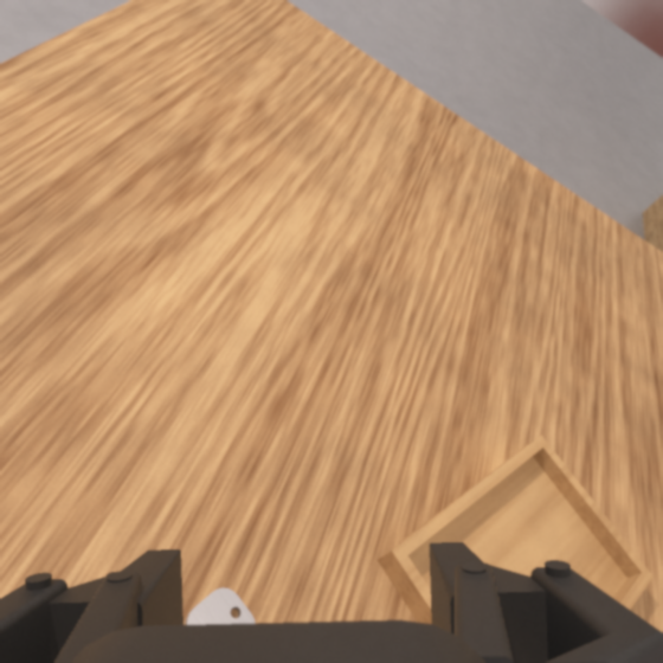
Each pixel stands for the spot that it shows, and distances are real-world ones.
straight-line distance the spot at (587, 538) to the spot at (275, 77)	366 millimetres
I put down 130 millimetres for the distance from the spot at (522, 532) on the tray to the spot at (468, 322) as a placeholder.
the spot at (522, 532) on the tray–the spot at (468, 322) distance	133 millimetres
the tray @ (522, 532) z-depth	301 millimetres
